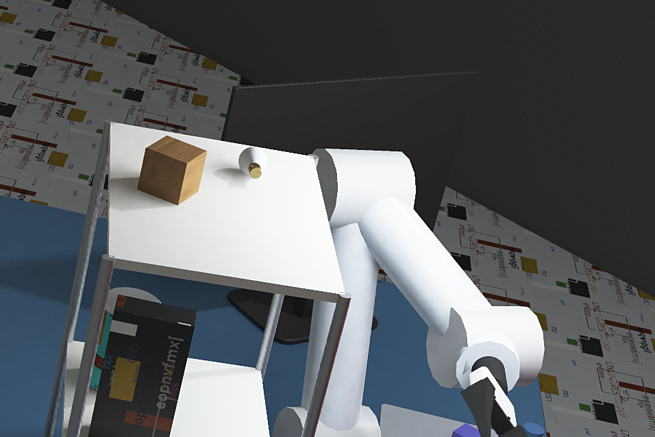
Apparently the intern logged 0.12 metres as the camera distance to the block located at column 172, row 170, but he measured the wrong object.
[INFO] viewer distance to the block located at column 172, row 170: 1.89 metres
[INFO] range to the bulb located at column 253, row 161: 1.99 metres
